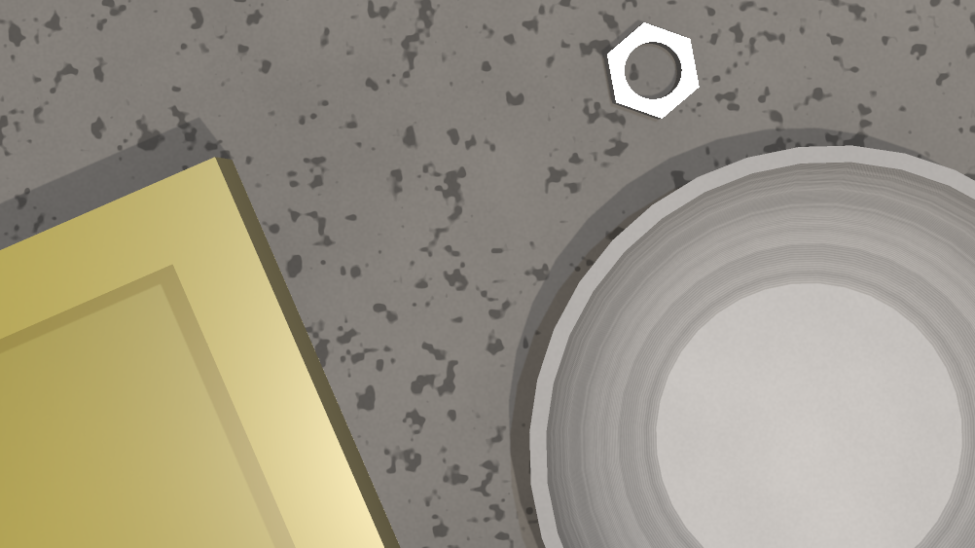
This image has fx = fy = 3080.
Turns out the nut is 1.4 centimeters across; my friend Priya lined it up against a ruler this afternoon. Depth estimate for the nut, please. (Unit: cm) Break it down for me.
Actual span = 1.4 cm (your figure)
Edge pixels: (613, 103), (688, 39)
Span in pixels = √((688 - 613)² + (103 - 39)²) = 99 px
Distance = focal length · actual span / span in pixels = 3080 · 1.4 / 99 = 43.6 cm
